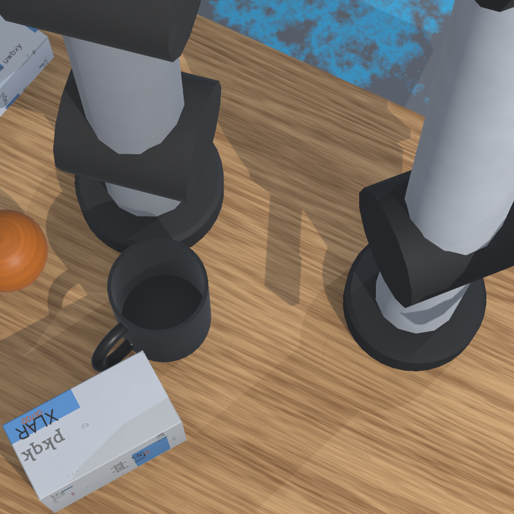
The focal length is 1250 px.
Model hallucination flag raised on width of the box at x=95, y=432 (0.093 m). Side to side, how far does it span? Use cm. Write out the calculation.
Depth ≈ 91.8 cm
Edges: (25, 470), (166, 394)
Span in the image = √((166 − 25)² + (470 − 394)²) = 160 px
True span = depth × span in the image ÷ focal length = 91.8 × 160 ÷ 1250 = 11.8 cm
